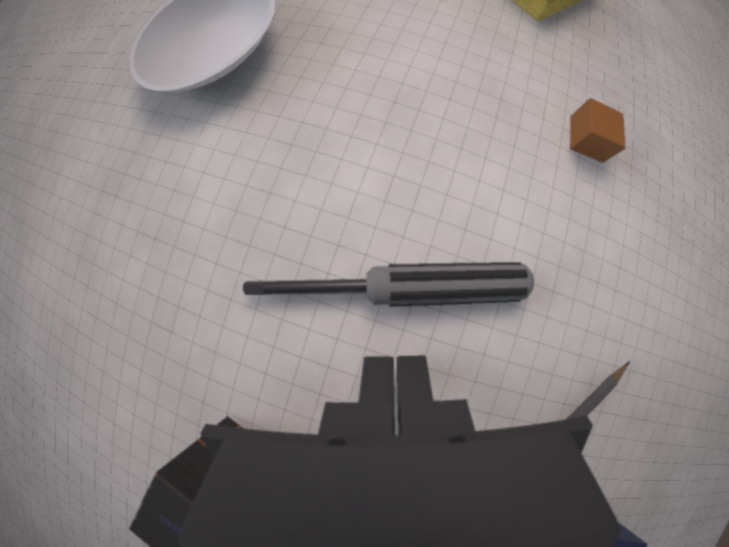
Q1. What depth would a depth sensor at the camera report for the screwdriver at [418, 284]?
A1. ~15 centimetres.

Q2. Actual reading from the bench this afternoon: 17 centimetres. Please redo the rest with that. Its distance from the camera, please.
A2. 17 centimetres.

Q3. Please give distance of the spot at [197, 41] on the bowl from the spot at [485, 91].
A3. ~22 centimetres.

